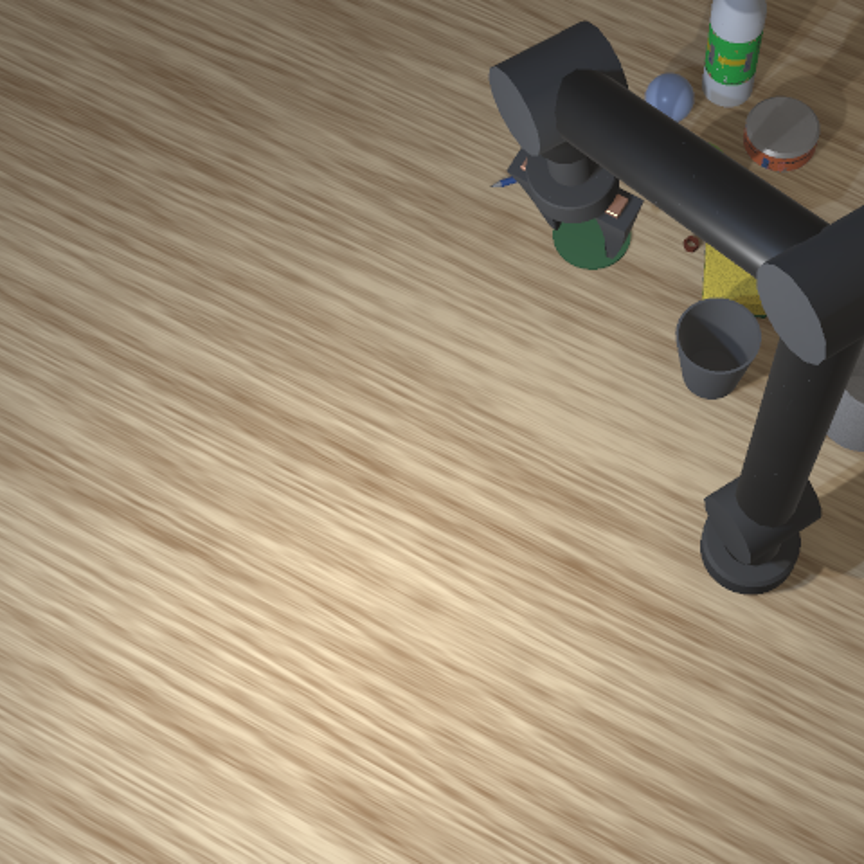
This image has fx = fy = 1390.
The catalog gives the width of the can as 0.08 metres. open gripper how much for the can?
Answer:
0.08 metres.
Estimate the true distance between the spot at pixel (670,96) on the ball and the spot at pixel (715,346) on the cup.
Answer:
Around 0.29 metres.
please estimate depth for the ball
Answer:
Around 1.5 metres.
